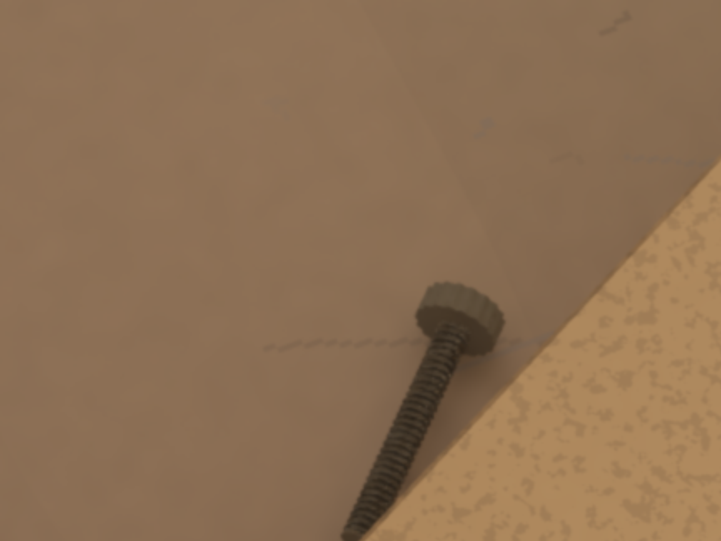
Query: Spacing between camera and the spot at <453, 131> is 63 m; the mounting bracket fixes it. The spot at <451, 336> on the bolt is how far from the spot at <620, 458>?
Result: 6.4 cm.
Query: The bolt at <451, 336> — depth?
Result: 60.9 cm.
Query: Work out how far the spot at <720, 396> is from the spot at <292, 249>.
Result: 8.5 cm.
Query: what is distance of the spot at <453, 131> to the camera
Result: That 63 m doesn't fit this picture. I'd estimate 63.1 cm.
